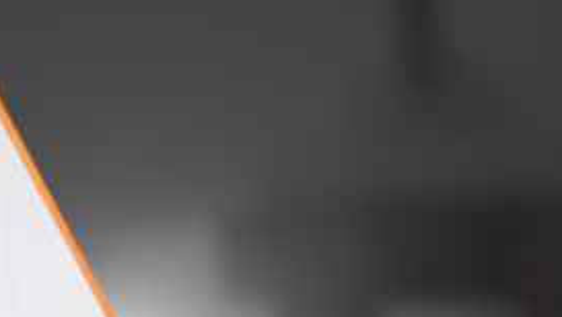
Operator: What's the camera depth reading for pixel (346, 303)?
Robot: around 10.5 cm
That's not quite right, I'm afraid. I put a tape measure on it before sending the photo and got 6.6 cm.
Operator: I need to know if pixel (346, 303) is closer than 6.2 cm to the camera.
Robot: no
